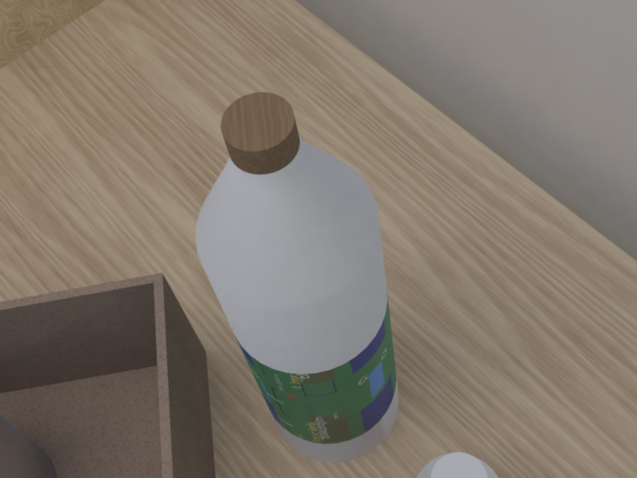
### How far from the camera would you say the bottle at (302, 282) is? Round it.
39 cm.

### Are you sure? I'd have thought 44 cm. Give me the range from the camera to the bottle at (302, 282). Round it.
39 cm.

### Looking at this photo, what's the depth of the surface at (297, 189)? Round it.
37 cm.

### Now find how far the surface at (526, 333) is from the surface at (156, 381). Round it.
27 cm.

